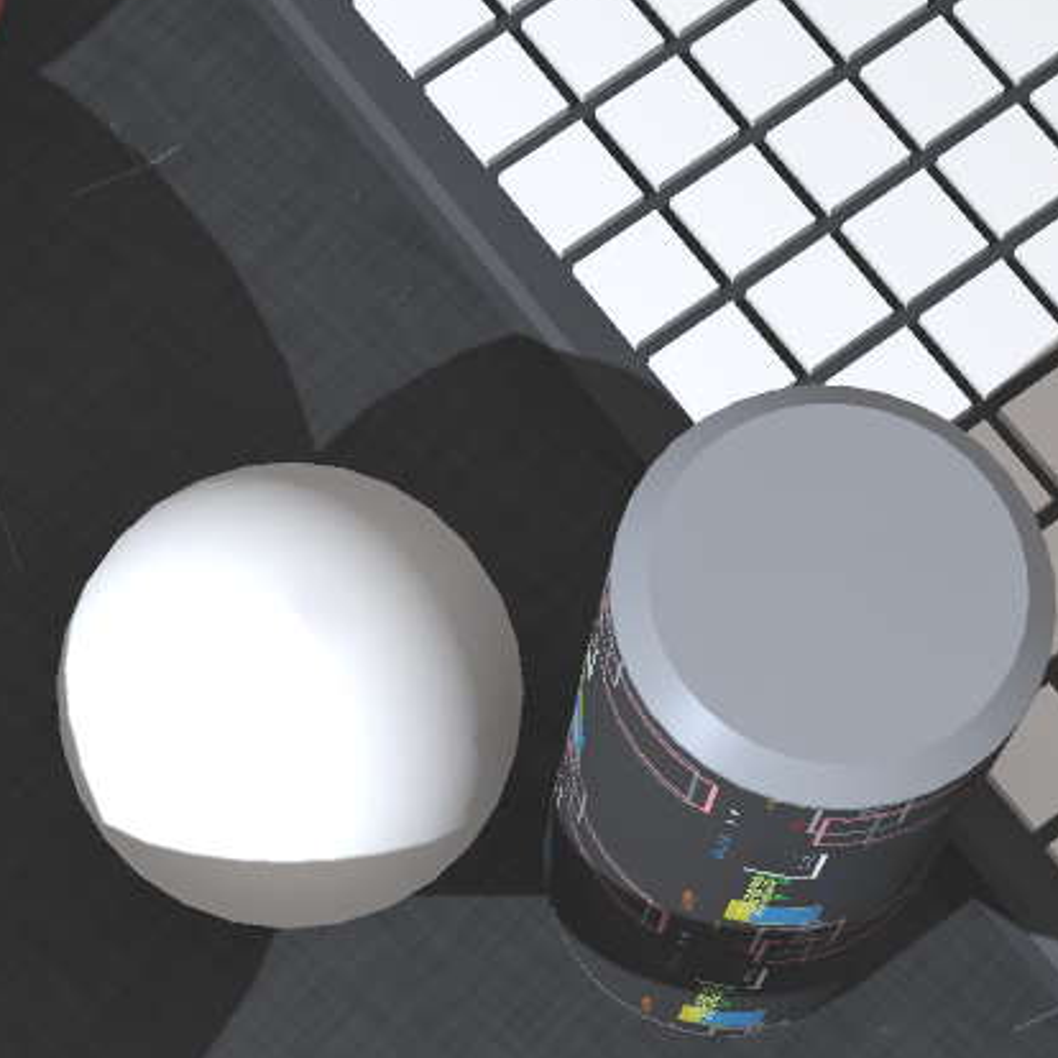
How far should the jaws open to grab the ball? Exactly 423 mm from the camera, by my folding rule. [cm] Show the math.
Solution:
Depth = 42.3 cm, as given
Endpoints: (126, 859), (453, 532)
Span in pixels = √((453 - 126)² + (859 - 532)²) = 462 px
Focal length ≈ 3860 px
Real span = depth × span in pixels / focal length = 42.3 × 462 / 3860 = 5.1 cm
